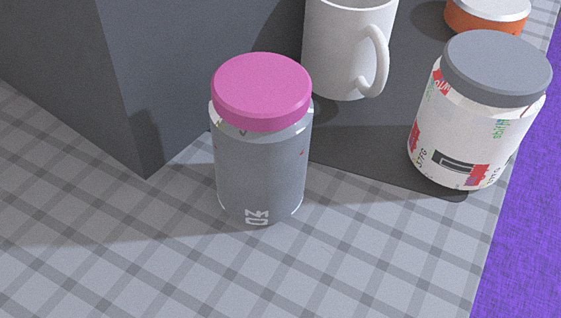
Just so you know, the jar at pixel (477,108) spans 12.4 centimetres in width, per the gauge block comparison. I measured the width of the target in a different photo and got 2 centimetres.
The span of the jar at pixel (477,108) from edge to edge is 12.4 centimetres.
